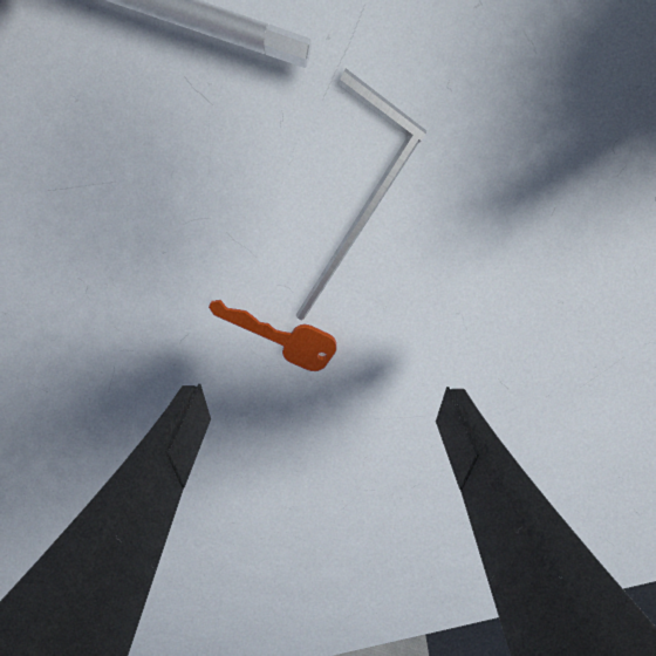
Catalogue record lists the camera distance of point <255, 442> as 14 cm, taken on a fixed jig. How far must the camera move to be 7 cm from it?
7 cm
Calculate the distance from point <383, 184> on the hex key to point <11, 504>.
26 cm
